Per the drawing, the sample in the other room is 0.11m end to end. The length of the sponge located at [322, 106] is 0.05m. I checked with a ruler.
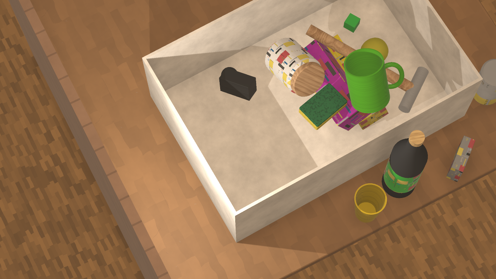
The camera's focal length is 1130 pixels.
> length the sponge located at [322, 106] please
0.05m.
